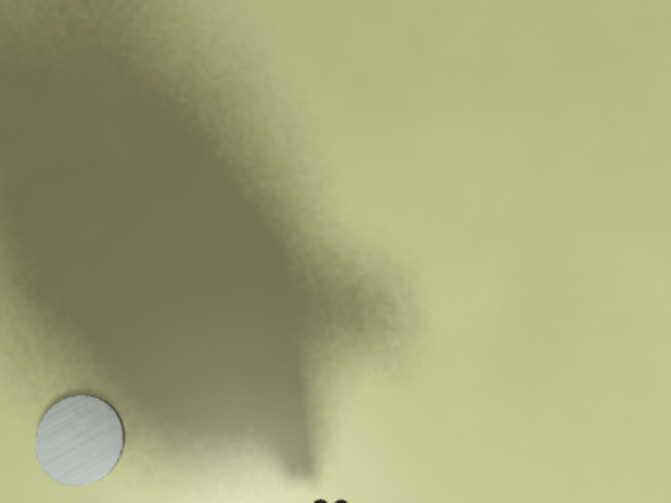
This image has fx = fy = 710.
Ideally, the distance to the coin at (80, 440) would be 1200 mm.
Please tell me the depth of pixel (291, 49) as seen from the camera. 209 mm
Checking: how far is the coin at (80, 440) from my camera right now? 184 mm
